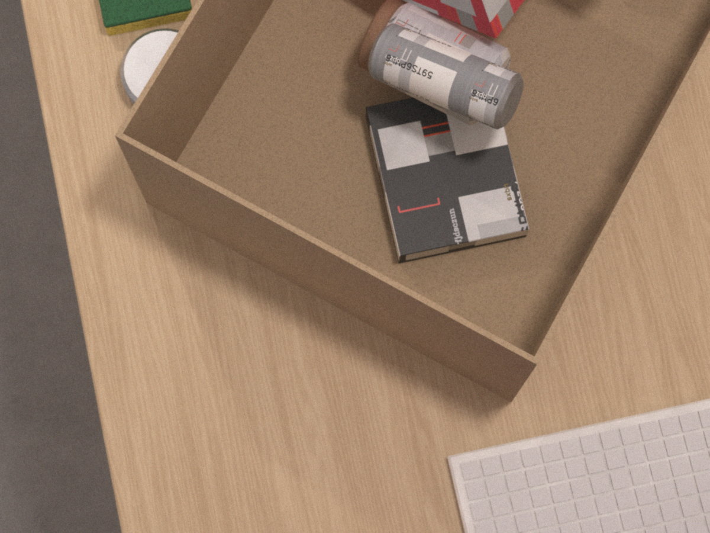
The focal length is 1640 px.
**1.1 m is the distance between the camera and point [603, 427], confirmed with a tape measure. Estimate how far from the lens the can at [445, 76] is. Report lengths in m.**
1.04

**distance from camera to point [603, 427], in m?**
1.1

